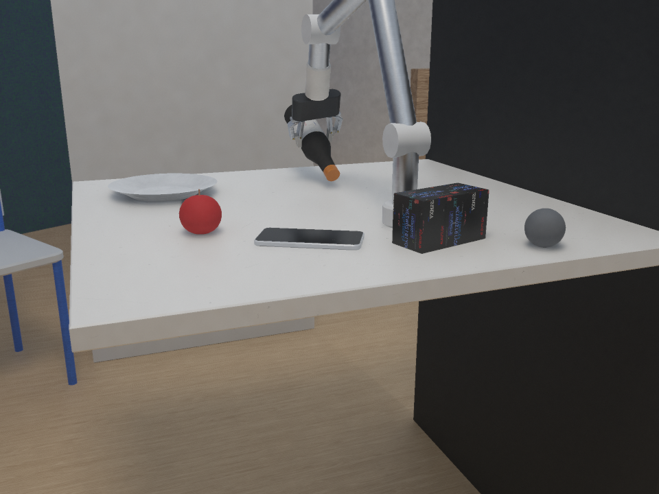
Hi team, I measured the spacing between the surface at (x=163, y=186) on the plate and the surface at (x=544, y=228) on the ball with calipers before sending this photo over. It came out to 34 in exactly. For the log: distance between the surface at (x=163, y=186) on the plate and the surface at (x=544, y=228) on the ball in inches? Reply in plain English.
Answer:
It's 34 in.
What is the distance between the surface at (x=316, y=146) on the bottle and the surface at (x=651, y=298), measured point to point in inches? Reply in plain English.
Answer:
30 in
